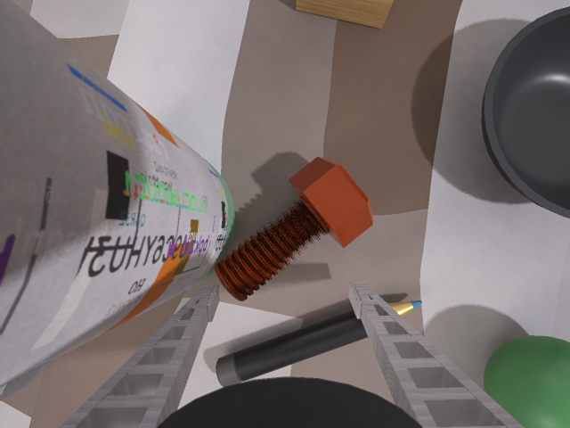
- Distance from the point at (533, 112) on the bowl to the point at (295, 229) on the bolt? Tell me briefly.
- It's about 4.7 inches.
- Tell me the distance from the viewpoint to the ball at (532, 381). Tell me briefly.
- About 4.2 inches.
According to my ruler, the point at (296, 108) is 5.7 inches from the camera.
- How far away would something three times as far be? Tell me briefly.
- It works out to 17.1 inches.
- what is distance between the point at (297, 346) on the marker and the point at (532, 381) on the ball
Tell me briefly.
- Straight line: 3.1 inches.
